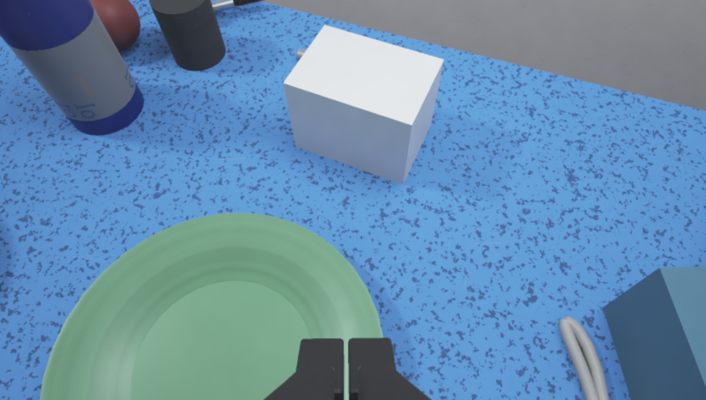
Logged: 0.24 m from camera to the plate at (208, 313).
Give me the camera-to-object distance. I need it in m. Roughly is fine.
I'll go with the given 0.24 m.
